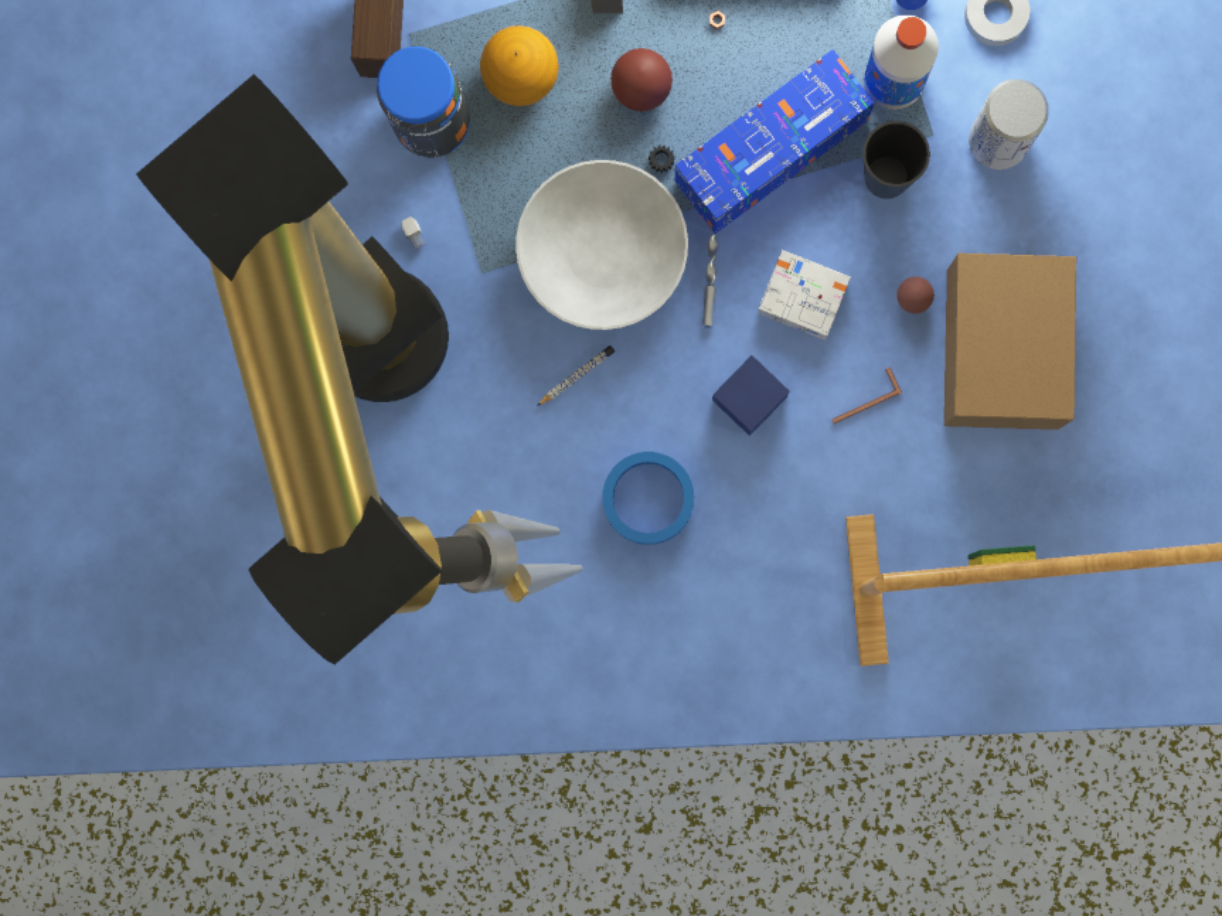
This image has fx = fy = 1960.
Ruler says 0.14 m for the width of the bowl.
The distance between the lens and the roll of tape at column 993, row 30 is 1.63 m.
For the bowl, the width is 0.14 m.
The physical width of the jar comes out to 0.06 m.
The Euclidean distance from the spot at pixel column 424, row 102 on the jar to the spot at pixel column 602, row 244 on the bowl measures 0.19 m.
